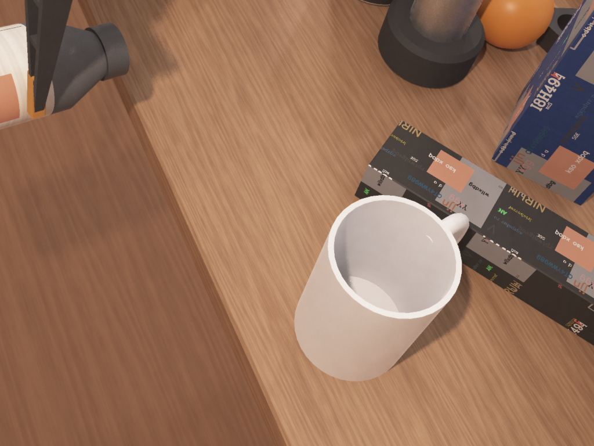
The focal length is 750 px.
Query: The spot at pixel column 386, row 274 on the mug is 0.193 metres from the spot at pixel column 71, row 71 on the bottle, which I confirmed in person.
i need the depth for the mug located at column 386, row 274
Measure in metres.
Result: 0.41 metres
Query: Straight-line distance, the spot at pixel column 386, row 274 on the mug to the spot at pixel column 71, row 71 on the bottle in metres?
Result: 0.193 metres
